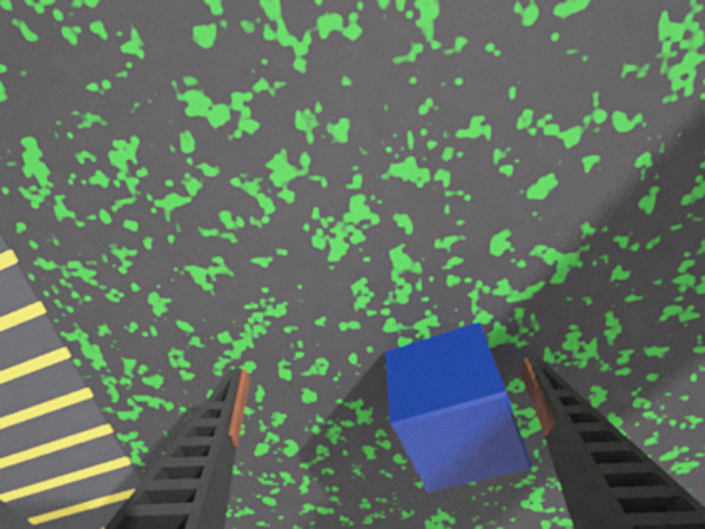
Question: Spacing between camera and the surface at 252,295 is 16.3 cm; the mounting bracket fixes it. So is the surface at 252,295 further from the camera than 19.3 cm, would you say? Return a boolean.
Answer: False

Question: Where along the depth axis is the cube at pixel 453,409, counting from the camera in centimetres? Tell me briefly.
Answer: The depth is 13.7 cm.

